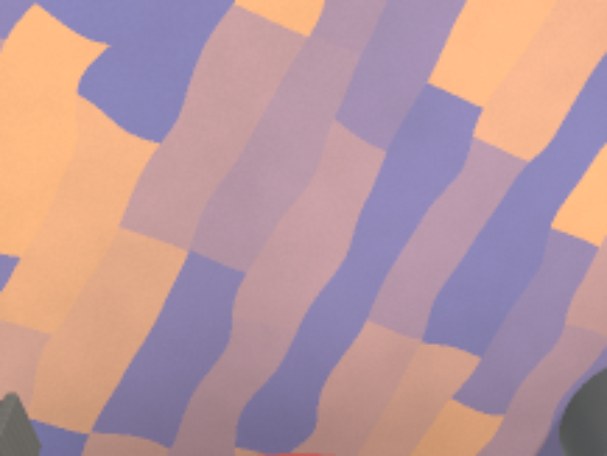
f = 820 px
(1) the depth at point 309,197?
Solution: Estimated at 19.7 centimetres.
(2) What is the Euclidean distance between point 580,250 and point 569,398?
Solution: About 4.8 centimetres, straight-line.
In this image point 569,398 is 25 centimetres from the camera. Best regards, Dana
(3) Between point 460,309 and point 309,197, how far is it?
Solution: It comes to 5.7 centimetres.
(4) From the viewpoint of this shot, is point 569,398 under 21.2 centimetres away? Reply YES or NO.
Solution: NO.
